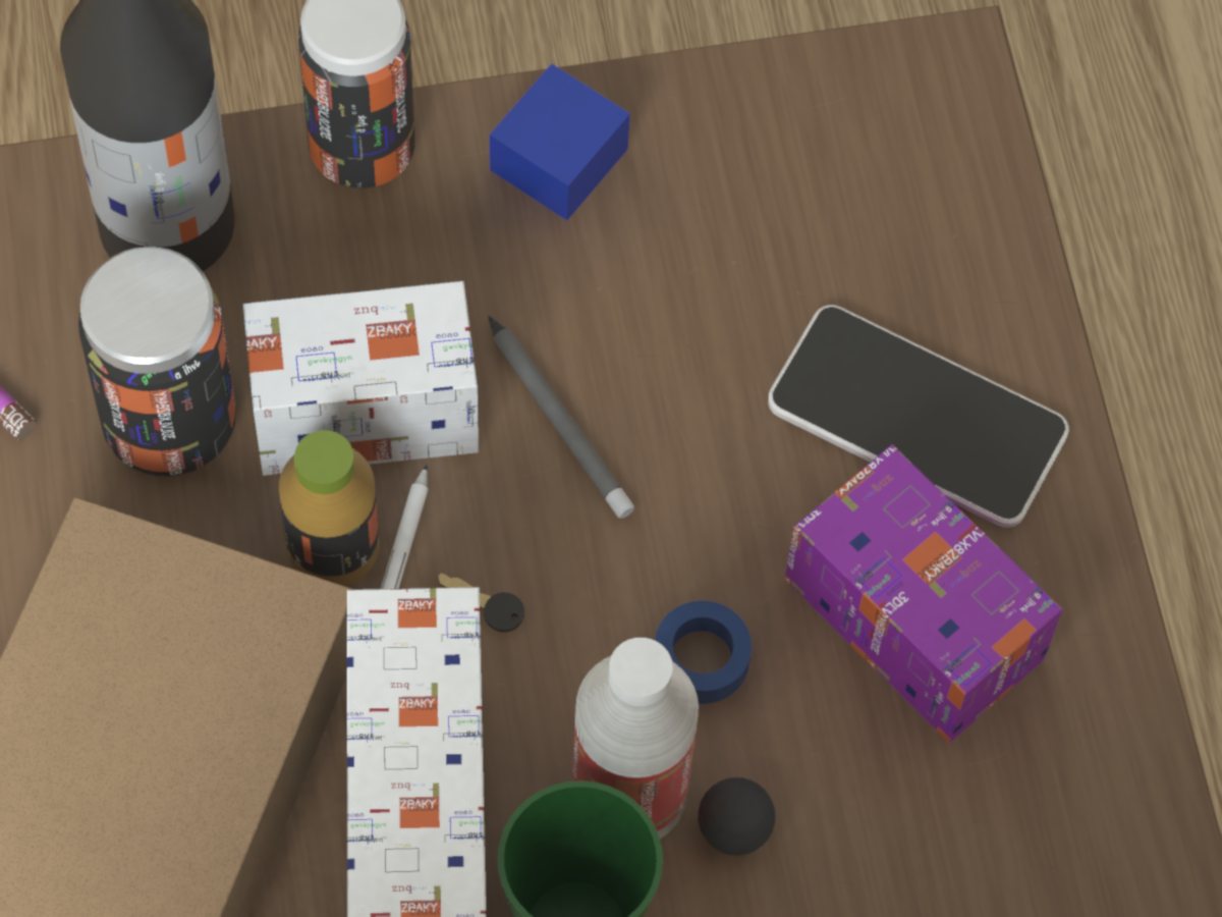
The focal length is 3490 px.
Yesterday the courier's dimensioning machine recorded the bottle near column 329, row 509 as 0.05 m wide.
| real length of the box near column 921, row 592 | 0.14 m |
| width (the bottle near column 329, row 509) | 0.05 m |
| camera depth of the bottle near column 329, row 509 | 1.85 m |
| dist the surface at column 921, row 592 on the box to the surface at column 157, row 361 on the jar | 0.42 m |
